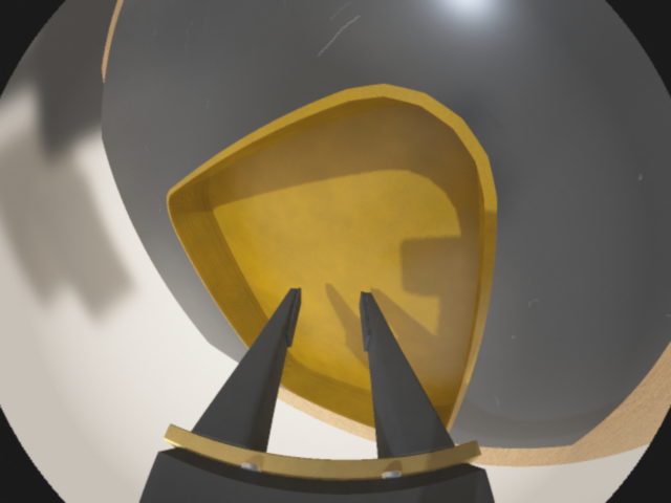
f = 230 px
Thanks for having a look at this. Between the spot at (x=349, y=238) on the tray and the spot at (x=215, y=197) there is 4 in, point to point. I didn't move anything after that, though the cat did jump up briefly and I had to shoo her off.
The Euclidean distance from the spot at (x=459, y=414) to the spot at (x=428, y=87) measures 9 in.
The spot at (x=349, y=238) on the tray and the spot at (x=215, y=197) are 4 in apart.
